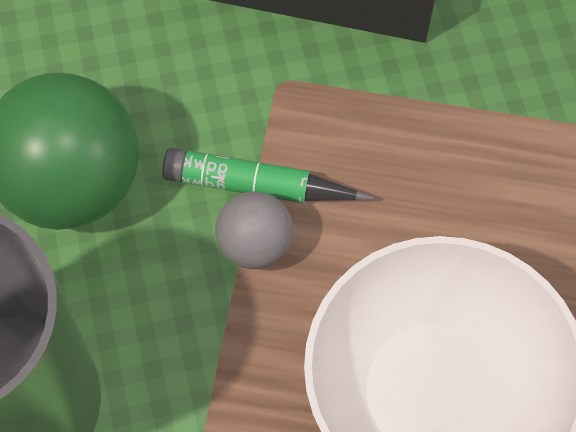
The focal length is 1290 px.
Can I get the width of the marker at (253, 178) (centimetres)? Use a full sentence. The marker at (253, 178) has a width of 1.3 cm.
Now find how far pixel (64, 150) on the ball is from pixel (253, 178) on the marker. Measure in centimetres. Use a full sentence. From pixel (253, 178) on the marker to pixel (64, 150) on the ball it is 8.9 cm.
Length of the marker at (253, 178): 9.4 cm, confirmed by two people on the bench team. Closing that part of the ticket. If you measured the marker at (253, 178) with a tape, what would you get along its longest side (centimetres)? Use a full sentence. The span of the marker at (253, 178) along its longest direction is 9.4 cm.
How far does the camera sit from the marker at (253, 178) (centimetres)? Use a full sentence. The marker at (253, 178) has a depth from the camera of 57 cm.
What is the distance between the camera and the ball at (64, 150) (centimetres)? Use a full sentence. The camera is separated from the ball at (64, 150) by 52.2 cm.
